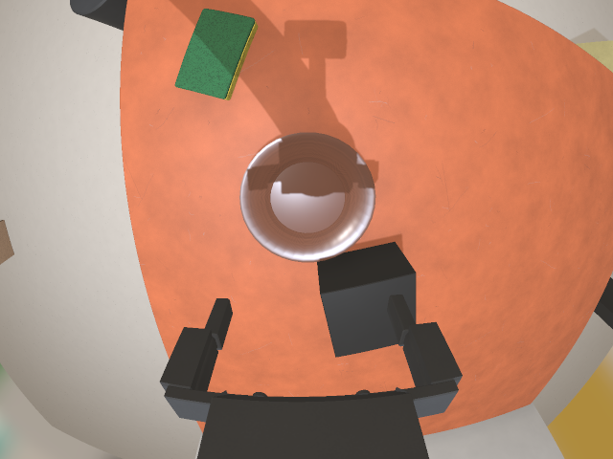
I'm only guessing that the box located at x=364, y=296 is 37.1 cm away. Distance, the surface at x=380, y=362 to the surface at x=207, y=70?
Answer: roughly 47.4 cm
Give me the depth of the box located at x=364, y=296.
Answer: roughly 27.1 cm
